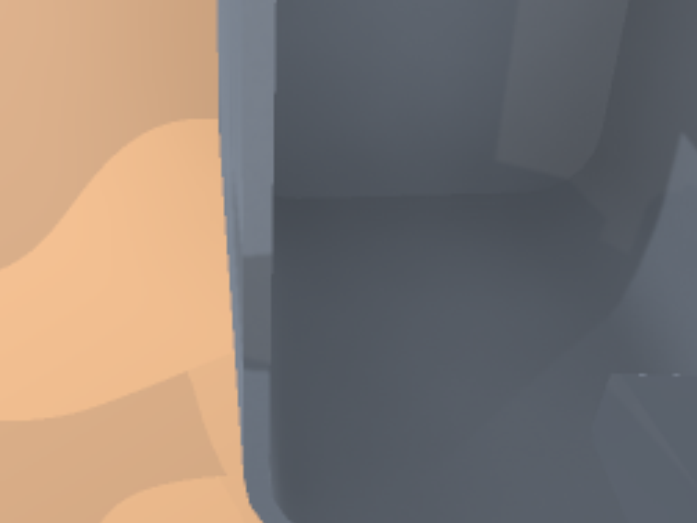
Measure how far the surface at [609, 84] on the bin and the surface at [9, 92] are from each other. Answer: The distance from the surface at [609, 84] on the bin to the surface at [9, 92] is 11.6 centimetres.
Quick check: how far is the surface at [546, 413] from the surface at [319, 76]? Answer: The straight-line distance between the surface at [546, 413] and the surface at [319, 76] is 7.3 centimetres.
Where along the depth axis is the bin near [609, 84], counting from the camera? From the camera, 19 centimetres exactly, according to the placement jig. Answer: The z-distance from the camera to the bin near [609, 84] is 19 centimetres.
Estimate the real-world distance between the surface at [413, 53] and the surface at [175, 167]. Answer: The 3D distance between the surface at [413, 53] and the surface at [175, 167] comes to 5.2 centimetres.
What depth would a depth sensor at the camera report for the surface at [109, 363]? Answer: In camera coordinates, the surface at [109, 363] has a depth of 21.5 centimetres.
